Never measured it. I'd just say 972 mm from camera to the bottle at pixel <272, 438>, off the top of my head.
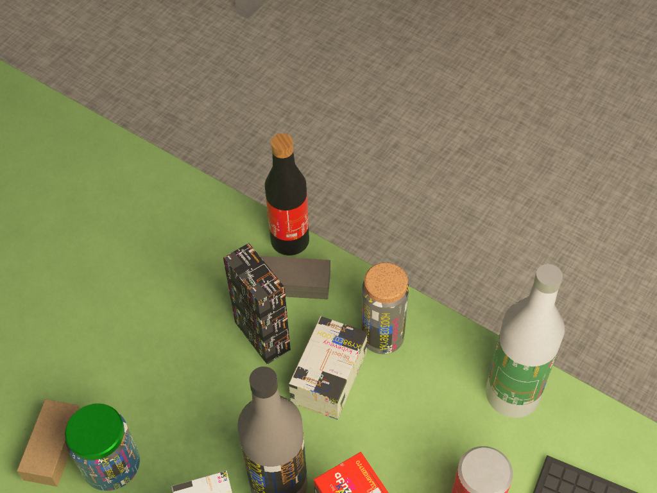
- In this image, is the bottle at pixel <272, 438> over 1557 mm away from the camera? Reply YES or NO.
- NO
